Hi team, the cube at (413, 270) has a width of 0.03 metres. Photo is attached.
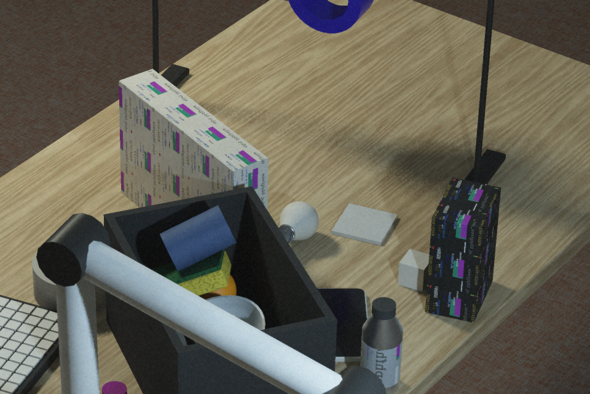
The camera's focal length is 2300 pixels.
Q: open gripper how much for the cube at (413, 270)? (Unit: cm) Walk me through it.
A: True size ≈ 3.0 cm (your figure)
There's nothing to calculate: the width is 3.0 cm.
